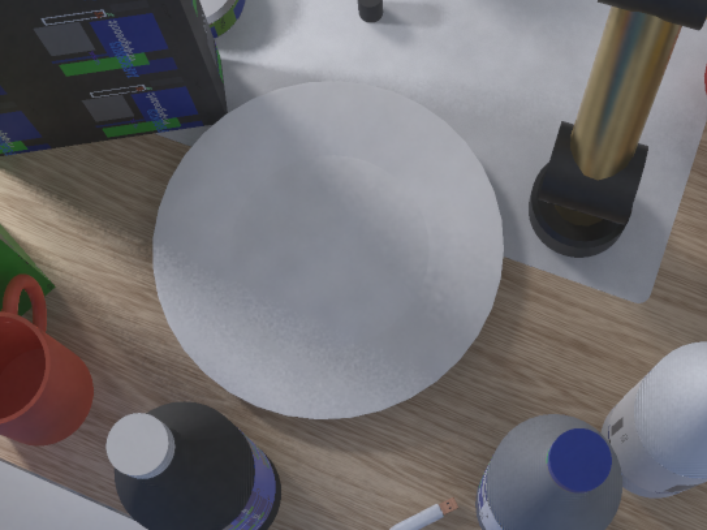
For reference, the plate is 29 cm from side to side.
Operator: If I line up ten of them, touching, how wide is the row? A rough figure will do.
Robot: Going by the figure you gave, it's 290 cm.
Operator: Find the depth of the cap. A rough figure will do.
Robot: That's 110 cm.
